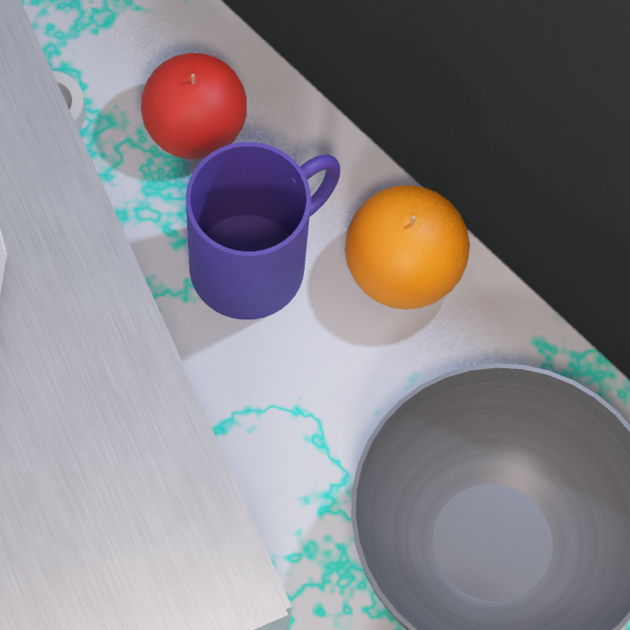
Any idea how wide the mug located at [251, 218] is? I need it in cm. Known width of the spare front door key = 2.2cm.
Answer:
8
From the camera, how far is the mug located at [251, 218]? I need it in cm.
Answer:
131
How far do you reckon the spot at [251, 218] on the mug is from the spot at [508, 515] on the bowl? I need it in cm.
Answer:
27
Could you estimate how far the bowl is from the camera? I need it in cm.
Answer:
124
